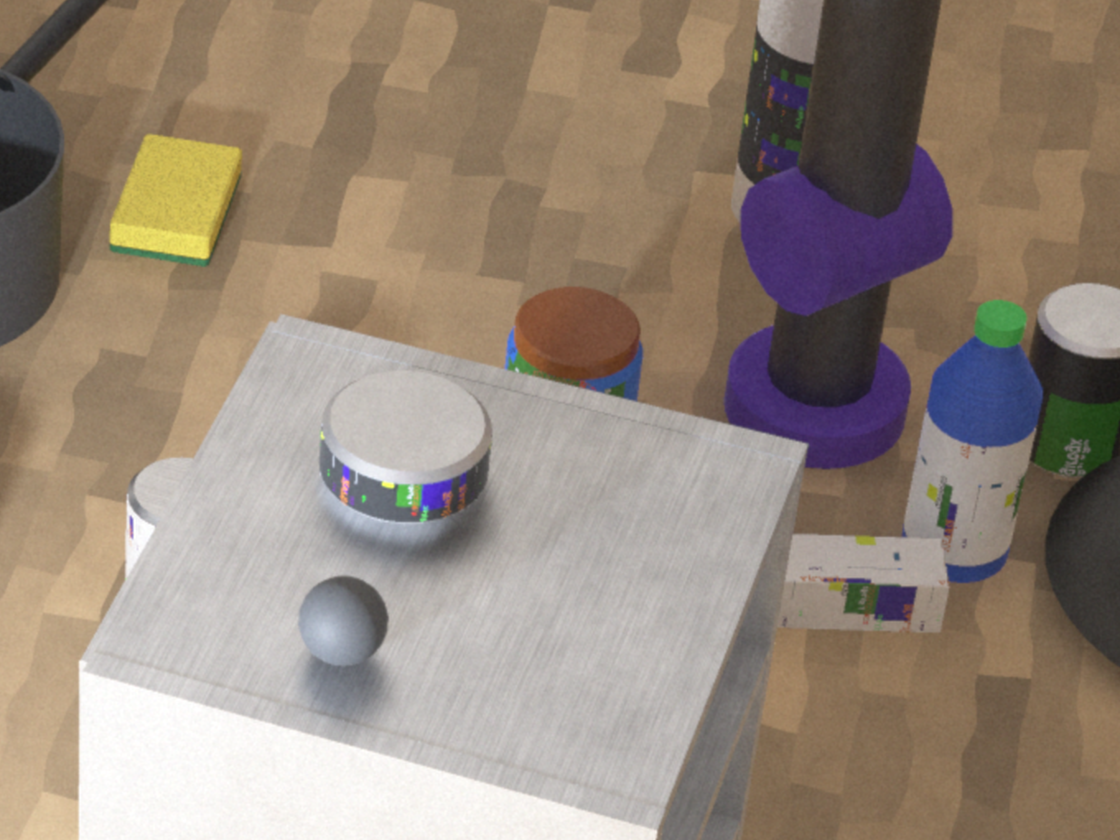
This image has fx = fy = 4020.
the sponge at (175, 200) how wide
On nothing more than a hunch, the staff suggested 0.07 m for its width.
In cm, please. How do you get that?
Distance ≈ 280.7 cm
Endpoints: (122, 191), (228, 208)
Apparent size = √((228 - 122)² + (208 - 191)²) = 107 px
Actual size = distance × apparent size / focal length = 280.7 × 107 / 4020 = 7.5 cm
